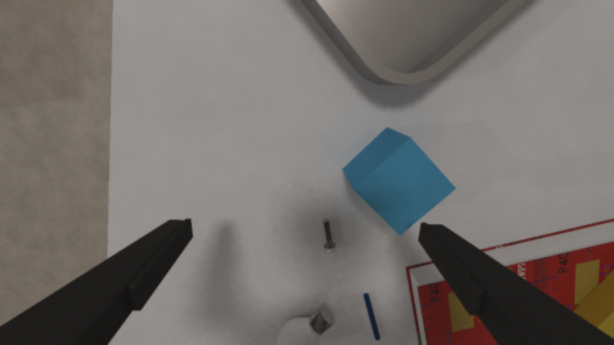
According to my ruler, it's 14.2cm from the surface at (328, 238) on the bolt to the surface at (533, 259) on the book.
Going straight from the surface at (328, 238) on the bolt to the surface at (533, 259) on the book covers 14.2cm.
